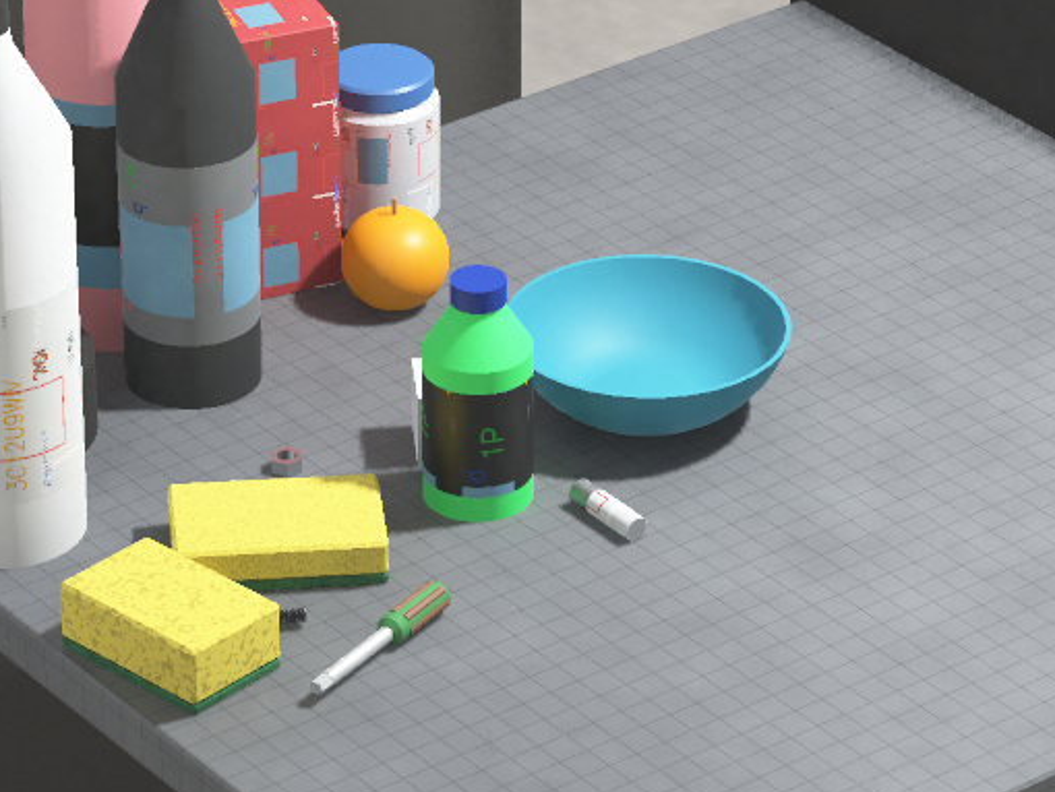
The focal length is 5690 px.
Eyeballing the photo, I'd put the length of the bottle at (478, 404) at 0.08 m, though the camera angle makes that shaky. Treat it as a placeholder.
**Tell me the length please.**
approx. 0.14 m

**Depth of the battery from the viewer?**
approx. 3.02 m

